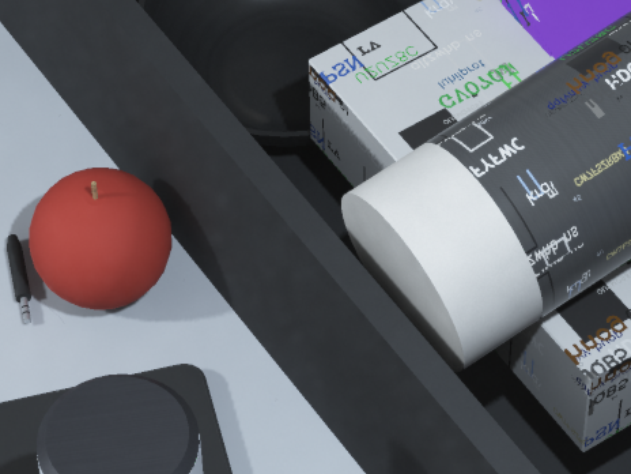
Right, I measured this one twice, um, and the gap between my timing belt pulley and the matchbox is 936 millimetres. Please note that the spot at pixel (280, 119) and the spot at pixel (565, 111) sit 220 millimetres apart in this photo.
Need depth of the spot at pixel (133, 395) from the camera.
993 millimetres
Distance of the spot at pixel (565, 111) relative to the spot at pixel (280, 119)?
220 millimetres
